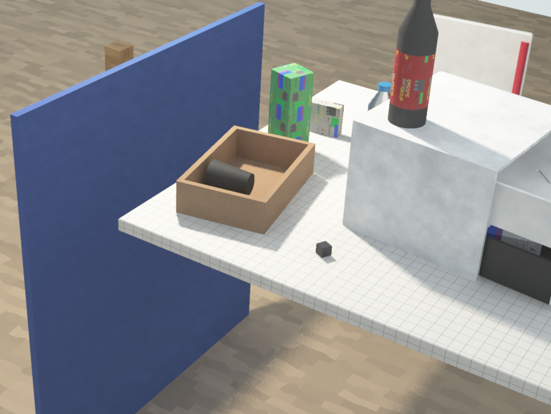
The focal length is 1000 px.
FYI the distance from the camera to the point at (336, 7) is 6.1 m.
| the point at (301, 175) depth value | 2.2 m. |
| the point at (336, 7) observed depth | 6.1 m. |
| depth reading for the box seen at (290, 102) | 2.3 m. |
